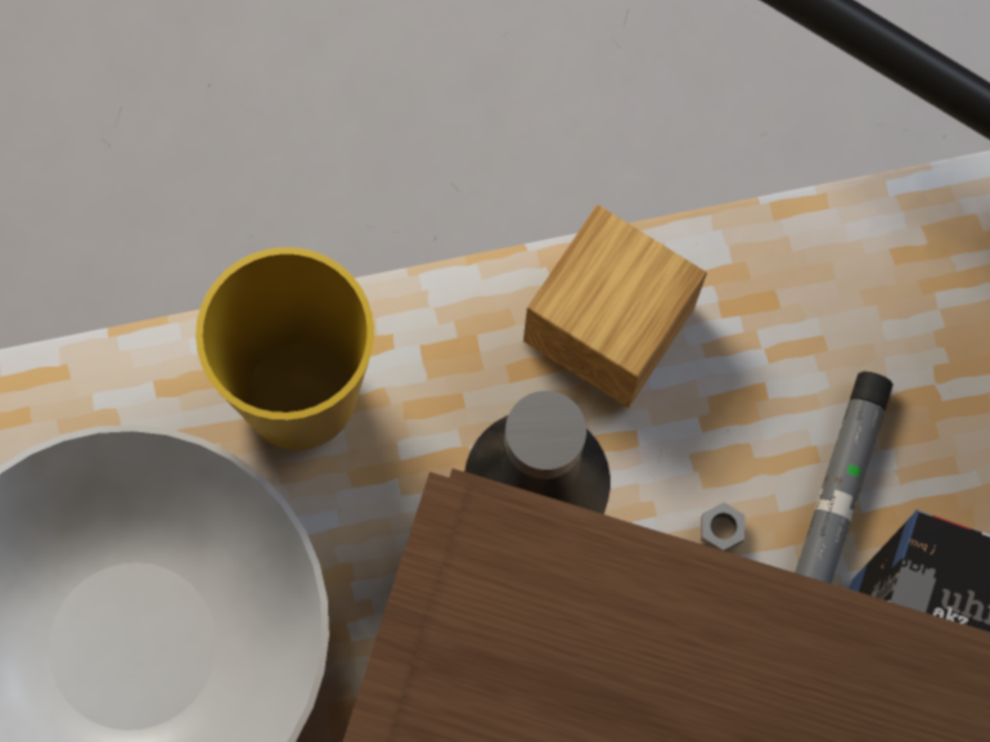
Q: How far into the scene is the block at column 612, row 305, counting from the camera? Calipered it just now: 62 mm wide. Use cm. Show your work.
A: Real span = 6.2 cm (given)
Edges: (555, 268), (672, 343)
Span in pixels = √((672 − 555)² + (343 − 268)²) = 139 px
Focal length ≈ 2520 px
Distance = focal length × real span ÷ span in pixels = 2520 × 6.2 ÷ 139 = 112.4 cm
